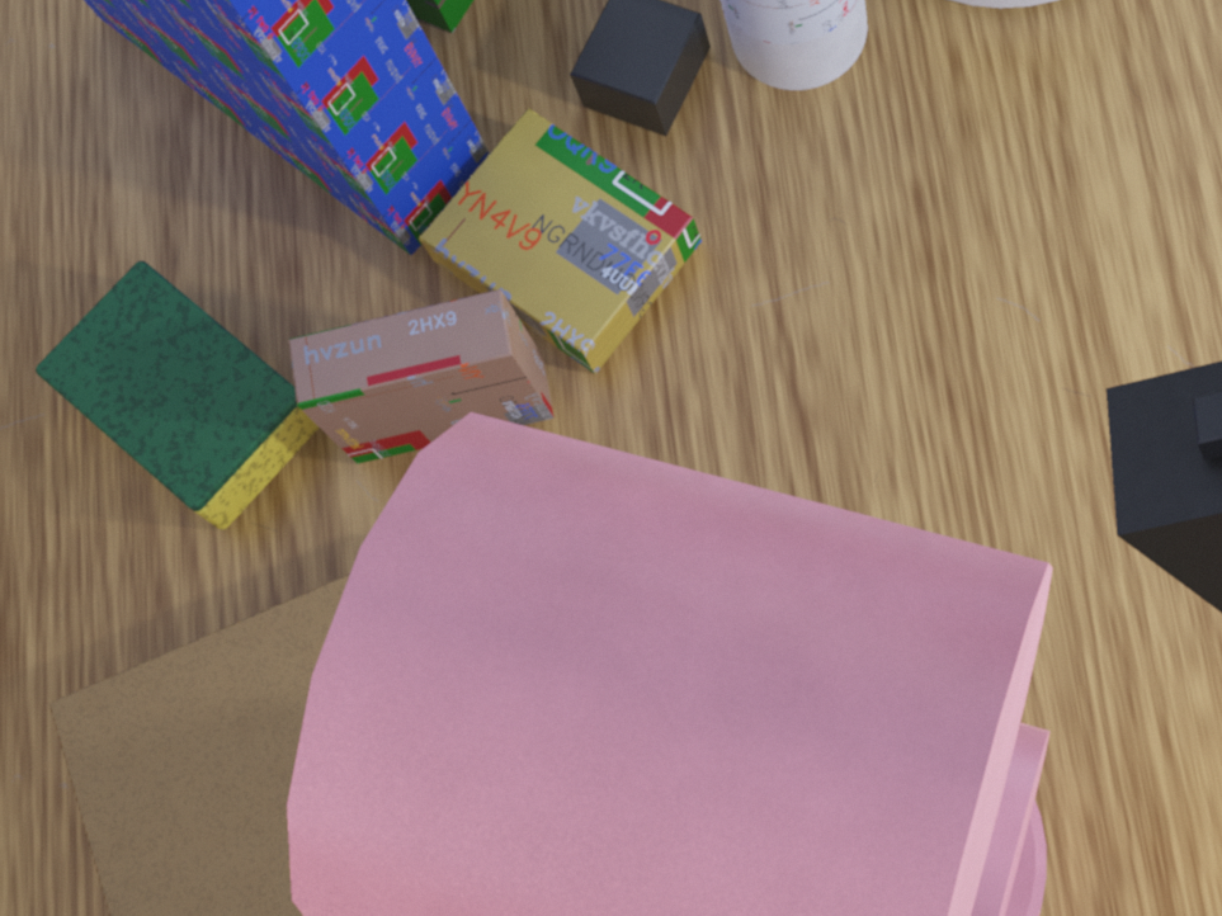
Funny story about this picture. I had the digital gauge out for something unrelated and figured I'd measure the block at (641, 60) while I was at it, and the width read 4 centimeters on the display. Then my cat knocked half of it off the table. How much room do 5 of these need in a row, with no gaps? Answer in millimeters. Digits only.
200
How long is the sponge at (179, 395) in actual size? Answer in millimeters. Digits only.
86
